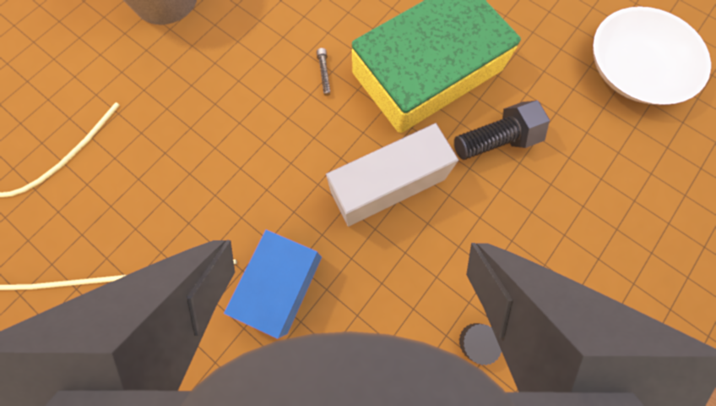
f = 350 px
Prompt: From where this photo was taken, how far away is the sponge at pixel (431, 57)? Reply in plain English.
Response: The sponge at pixel (431, 57) sits about 263 millimeters away.

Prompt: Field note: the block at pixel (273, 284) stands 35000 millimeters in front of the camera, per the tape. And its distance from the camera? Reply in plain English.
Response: Roughly 226 millimeters. The 35000 millimeters figure must have the wrong number or unit.

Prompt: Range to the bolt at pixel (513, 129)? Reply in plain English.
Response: Somewhere near 263 millimeters.

